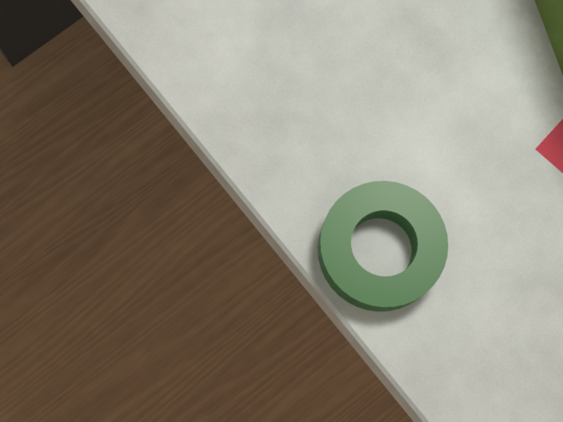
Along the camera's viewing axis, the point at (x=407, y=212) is 0.502 meters out.
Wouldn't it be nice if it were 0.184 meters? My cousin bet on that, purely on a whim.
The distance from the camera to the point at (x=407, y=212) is 0.502 meters.
